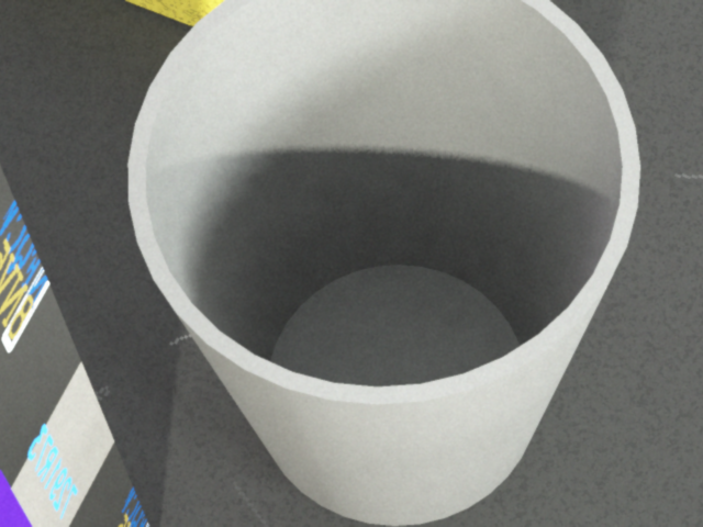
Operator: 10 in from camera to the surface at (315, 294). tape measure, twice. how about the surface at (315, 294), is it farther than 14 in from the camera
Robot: no
